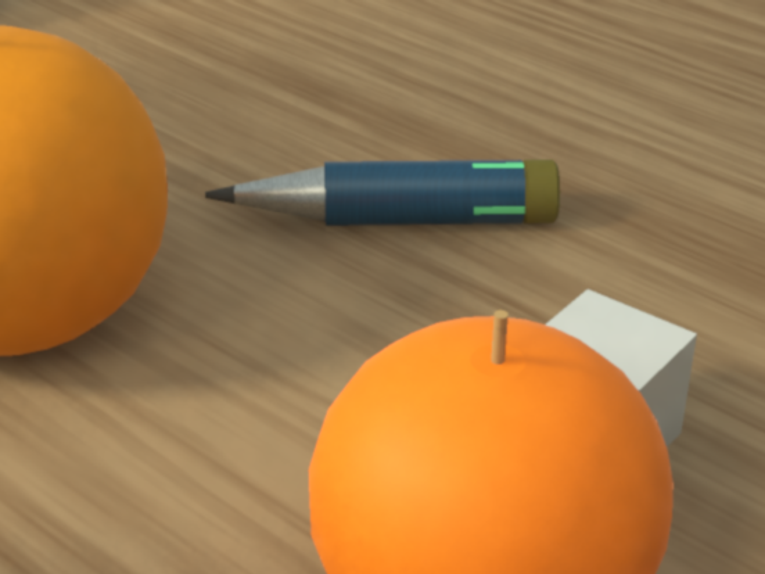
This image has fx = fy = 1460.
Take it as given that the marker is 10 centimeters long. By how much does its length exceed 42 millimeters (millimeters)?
58 millimeters
